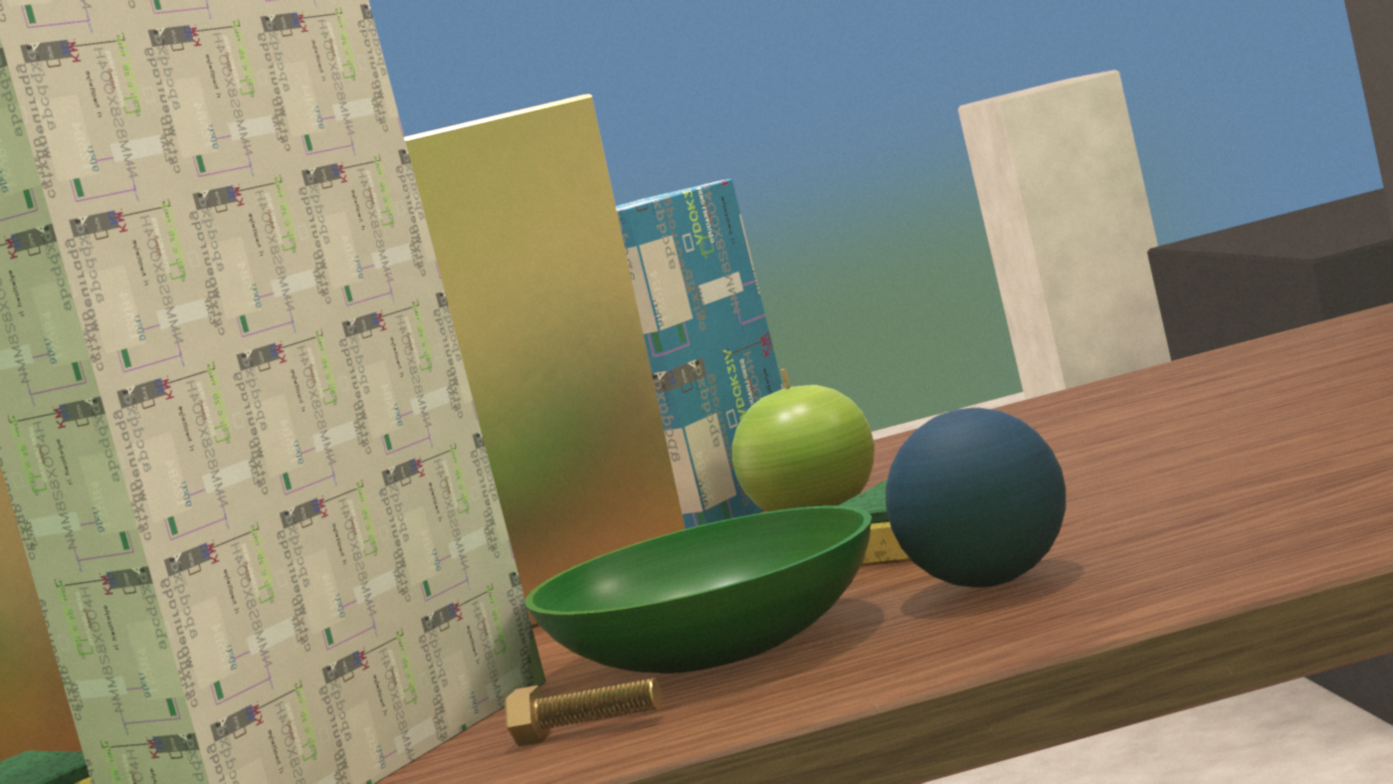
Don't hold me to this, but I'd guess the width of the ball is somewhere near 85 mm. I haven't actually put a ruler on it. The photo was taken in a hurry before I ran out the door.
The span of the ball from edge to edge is 69 mm.
